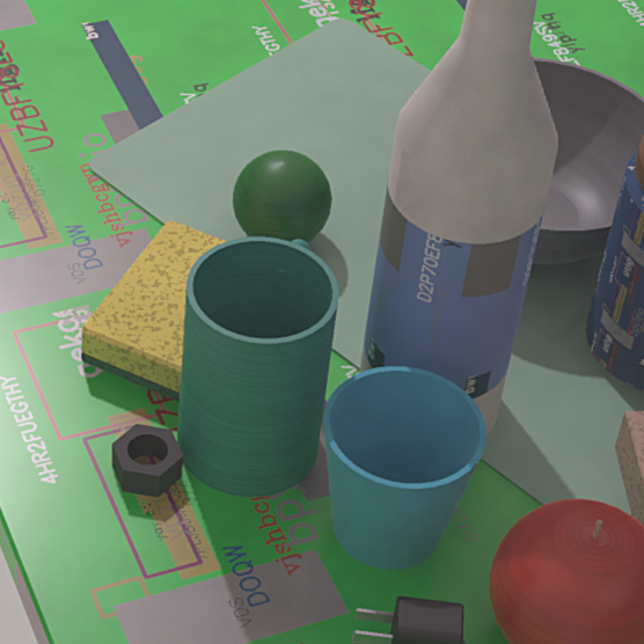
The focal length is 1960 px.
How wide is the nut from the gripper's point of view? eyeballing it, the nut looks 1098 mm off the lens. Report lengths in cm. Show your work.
Depth ≈ 99.0 cm
Edge pixels: (112, 454), (182, 466)
Apparent span = √((182 - 112)² + (466 - 454)²) = 71 px
Actual span = depth · apparent span / focal length = 99.0 · 71 / 1960 = 3.6 cm
